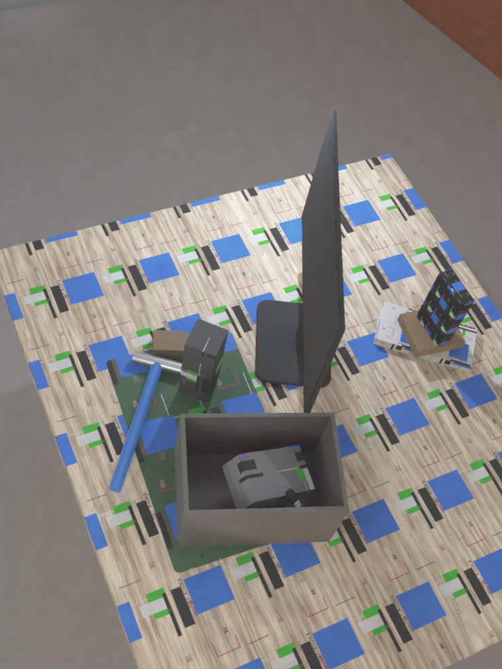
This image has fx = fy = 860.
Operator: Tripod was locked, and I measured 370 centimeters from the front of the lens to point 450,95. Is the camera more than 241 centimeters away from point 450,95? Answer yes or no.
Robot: Yes
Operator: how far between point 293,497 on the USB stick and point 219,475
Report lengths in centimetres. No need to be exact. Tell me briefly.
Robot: Straight line: 19 centimeters.
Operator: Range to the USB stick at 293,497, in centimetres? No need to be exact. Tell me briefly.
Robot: It's 155 centimeters away.
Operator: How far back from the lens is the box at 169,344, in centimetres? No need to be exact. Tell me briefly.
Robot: The camera is 179 centimeters from the box at 169,344.
